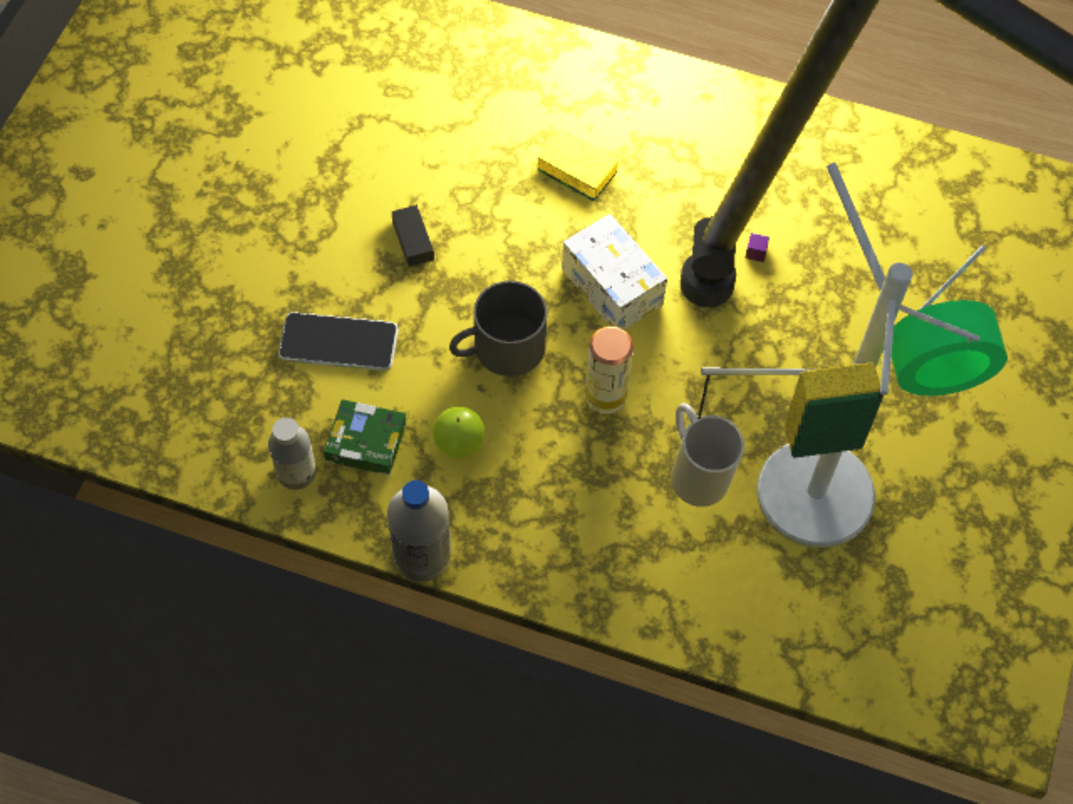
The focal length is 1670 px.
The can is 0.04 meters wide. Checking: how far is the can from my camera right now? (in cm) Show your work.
True size = 4.0 cm (your figure)
Endpoints: (587, 368), (628, 372)
Apparent size = √((628 − 587)² + (372 − 368)²) = 41 px
Distance from the camera = focal length × true size ÷ apparent size = 1670 × 4.0 ÷ 41 = 162.9 cm
